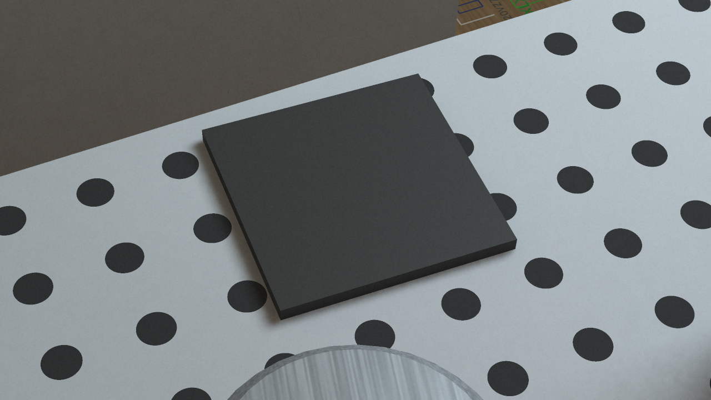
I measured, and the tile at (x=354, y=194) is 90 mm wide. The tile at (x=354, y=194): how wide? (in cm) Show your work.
Actual span ≈ 9.0 cm, as given
So the width is 9.0 cm.
